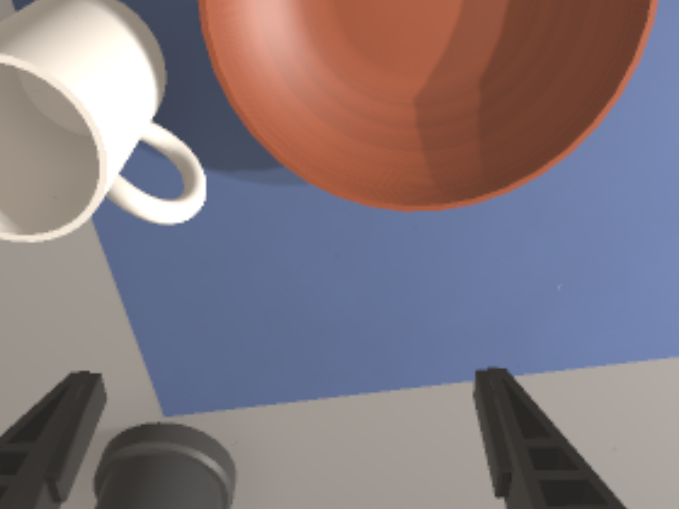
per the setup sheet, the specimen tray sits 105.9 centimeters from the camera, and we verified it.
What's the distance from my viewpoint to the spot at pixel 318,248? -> 40.9 centimeters
